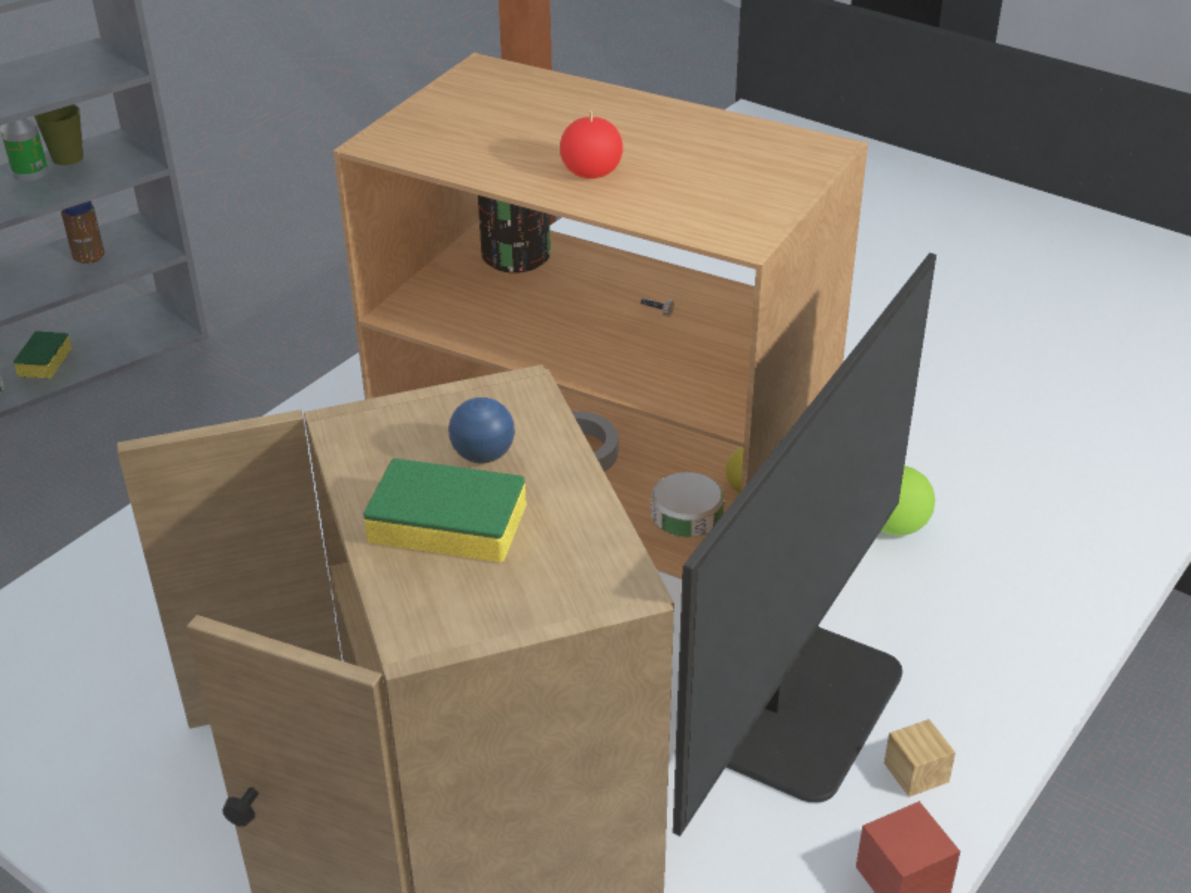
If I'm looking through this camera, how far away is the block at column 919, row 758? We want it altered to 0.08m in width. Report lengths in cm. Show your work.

True size ≈ 6.5 cm
Edges: (888, 769), (949, 746)
Apparent size = √((949 − 888)² + (769 − 746)²) = 65 px
Focal length ≈ 1520 px
Distance from the camera = focal length × true size ÷ apparent size = 1520 × 6.5 ÷ 65 = 152.0 cm
